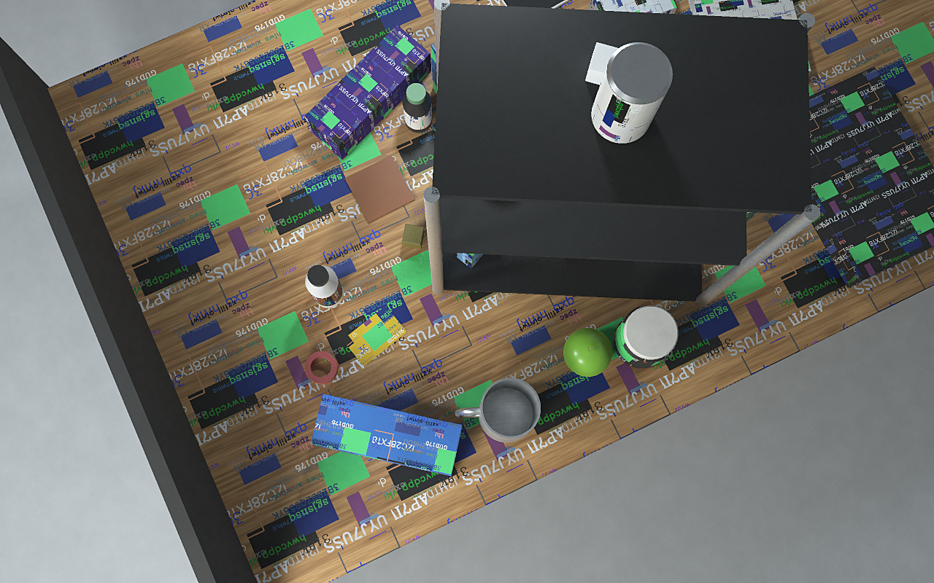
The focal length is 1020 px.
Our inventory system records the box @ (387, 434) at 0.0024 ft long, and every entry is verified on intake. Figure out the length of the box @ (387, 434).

0.0024 ft can't be right. It looks like about 0.7 ft.

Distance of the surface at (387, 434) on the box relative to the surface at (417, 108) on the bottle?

1.6 ft

